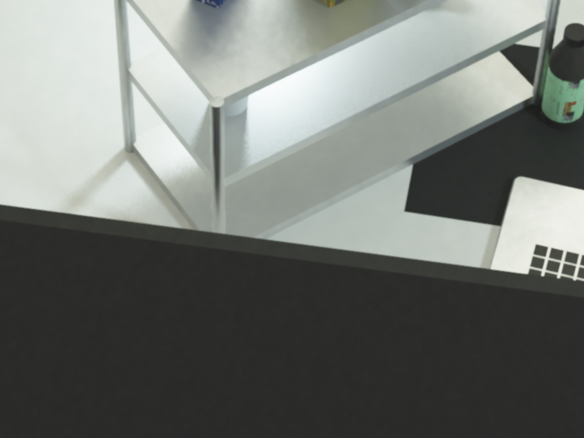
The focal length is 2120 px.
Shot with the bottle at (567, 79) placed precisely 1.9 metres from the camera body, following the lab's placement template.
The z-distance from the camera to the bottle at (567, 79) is 1.9 metres.
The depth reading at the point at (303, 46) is 1.7 metres.
